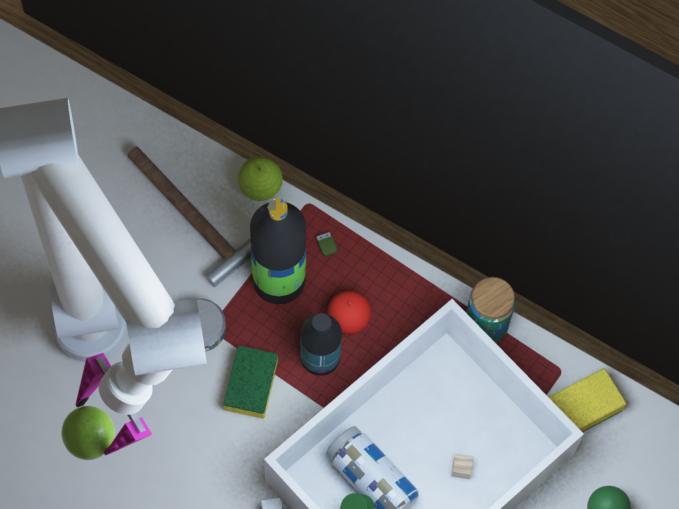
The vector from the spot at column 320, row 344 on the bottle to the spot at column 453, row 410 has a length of 0.26 m.
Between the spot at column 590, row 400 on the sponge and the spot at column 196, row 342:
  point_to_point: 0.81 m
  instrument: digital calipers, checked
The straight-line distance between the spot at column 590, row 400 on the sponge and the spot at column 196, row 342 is 0.81 m.
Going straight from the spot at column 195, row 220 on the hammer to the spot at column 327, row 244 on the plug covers 0.22 m.
